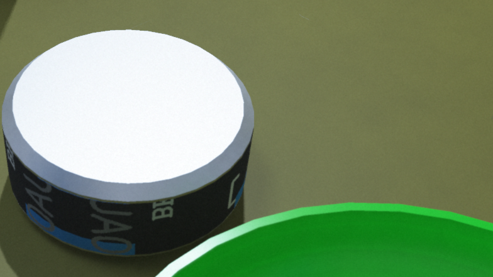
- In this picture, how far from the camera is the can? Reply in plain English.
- About 27.4 centimeters.
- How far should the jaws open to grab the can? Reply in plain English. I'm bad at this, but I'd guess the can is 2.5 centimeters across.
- About 8 centimeters across.
